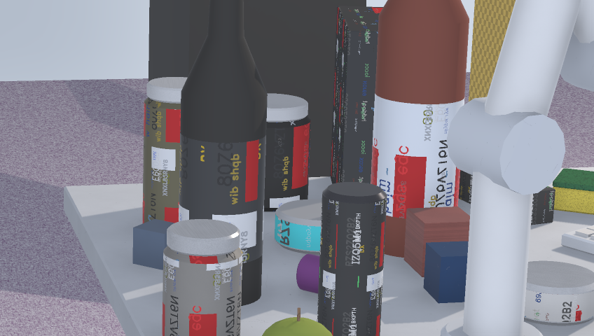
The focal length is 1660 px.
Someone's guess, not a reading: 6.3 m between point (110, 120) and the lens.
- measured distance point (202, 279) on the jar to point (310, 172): 2.2 m
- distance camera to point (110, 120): 5.3 m
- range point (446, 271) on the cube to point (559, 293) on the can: 0.1 m
